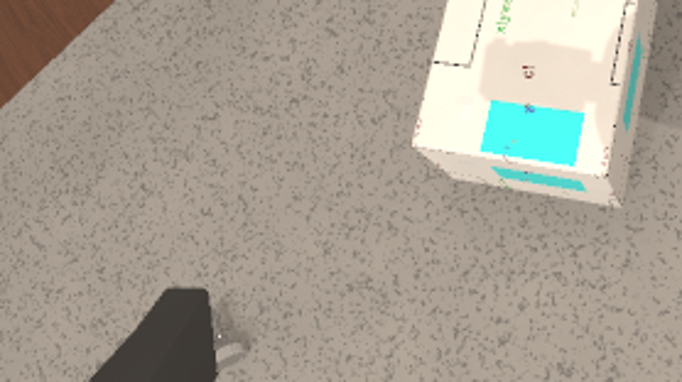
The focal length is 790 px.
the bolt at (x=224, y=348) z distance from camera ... 372 mm.
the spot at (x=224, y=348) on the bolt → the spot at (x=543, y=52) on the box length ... 192 mm.
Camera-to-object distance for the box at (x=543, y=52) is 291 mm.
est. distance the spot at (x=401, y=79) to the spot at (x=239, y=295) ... 126 mm.
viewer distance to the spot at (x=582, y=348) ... 320 mm.
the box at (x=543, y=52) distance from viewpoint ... 291 mm.
